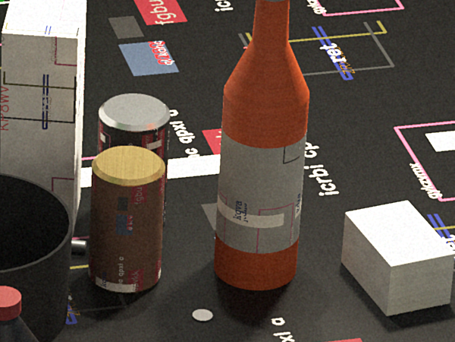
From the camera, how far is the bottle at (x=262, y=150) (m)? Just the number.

2.66

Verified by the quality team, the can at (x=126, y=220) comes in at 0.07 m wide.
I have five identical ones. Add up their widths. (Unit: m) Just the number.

0.35

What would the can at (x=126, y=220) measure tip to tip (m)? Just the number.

0.14

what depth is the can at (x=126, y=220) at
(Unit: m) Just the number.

2.87

